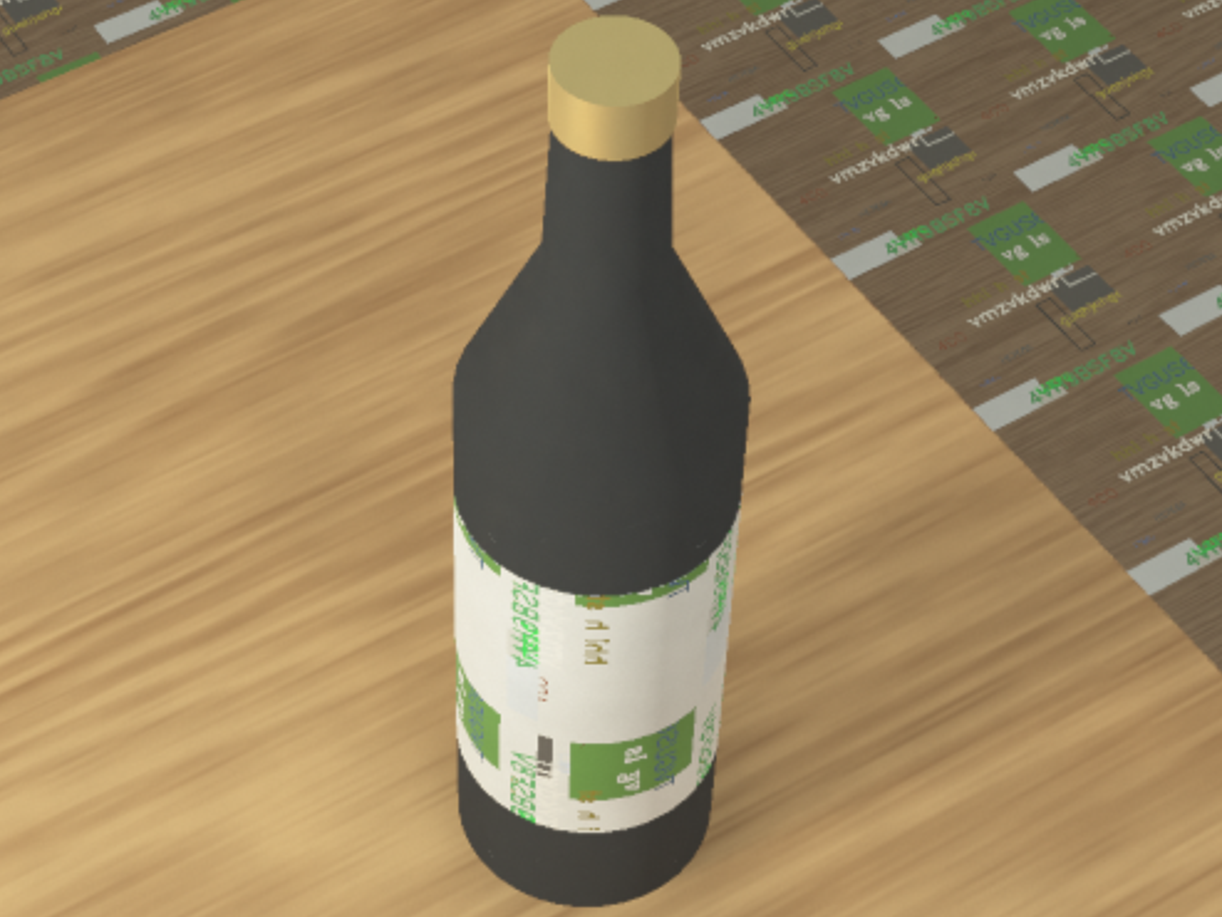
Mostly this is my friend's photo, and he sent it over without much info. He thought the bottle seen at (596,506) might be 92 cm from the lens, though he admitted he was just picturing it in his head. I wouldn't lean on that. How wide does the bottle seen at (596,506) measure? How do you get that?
Distance from the camera ~ 81.1 cm
Endpoints: (455, 462), (745, 459)
Size in pixels = sqrt((745 - 455)**2 + (462 - 459)**2) = 290 px
Focal length ~ 3200 px
Real size = distance from the camera * size in pixels / focal length = 81.1 * 290 / 3200 = 7.3 cm
